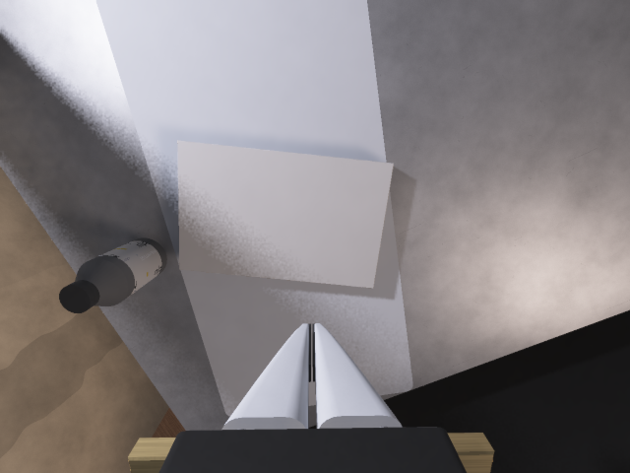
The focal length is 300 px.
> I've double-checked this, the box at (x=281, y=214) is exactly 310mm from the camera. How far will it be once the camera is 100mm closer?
That comes to 210mm.
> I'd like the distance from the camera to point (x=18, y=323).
That's 440mm.
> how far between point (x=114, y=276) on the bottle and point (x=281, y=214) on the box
It comes to 162mm.
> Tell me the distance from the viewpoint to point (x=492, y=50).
The camera is 297mm from point (x=492, y=50).
